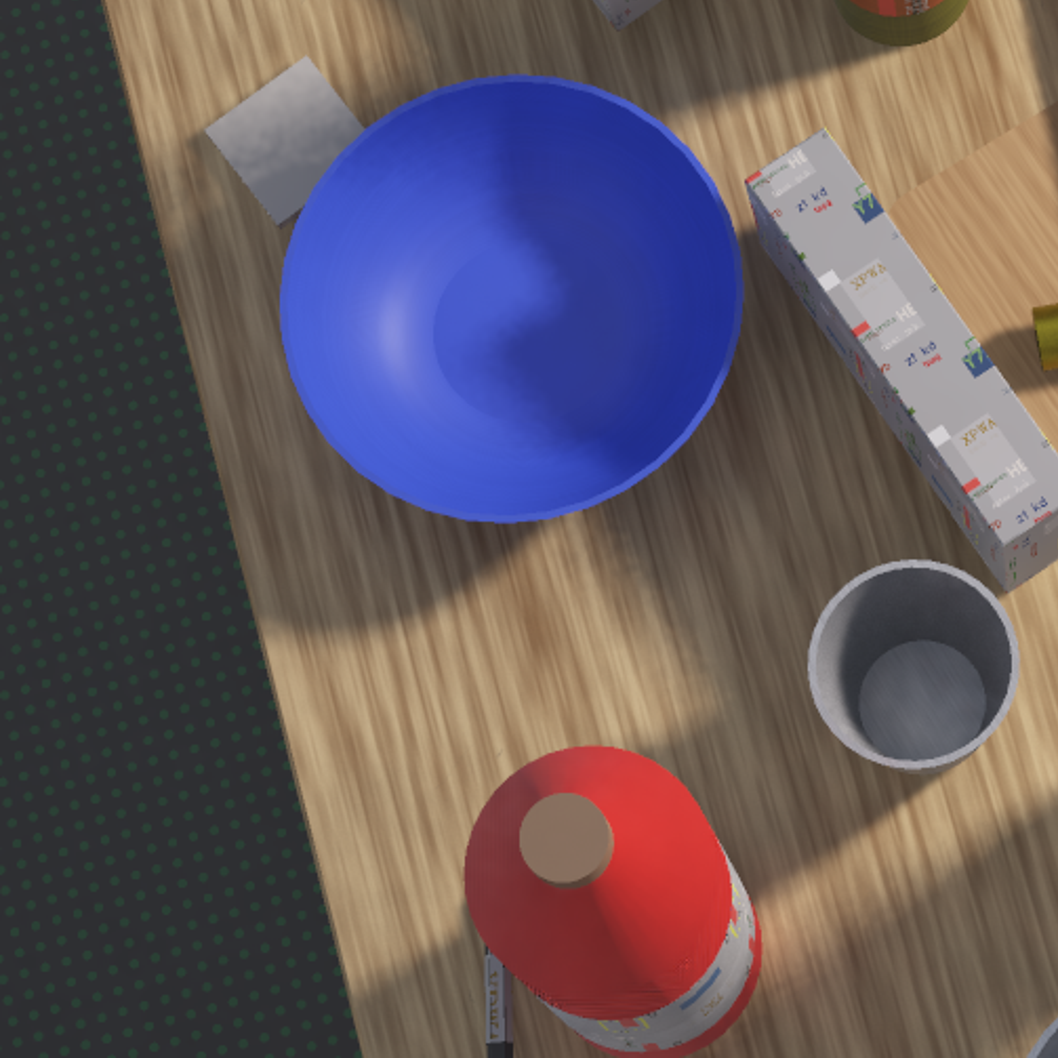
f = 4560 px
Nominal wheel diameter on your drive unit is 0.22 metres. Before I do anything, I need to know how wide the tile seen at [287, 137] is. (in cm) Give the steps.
Distance from the camera ≈ 190.3 cm
Endpoints: (242, 180), (342, 102)
Span in the image = √((342 − 242)² + (180 − 102)²) = 127 px
True span = distance from the camera × span in the image ÷ focal length = 190.3 × 127 ÷ 4560 = 5.3 cm
